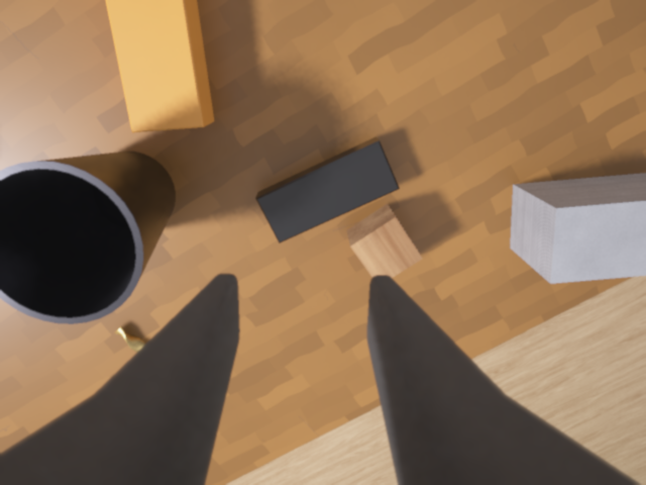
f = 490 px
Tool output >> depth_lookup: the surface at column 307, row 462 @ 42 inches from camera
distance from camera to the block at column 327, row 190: 8.2 inches
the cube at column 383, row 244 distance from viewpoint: 8.1 inches
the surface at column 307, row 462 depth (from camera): 42 inches
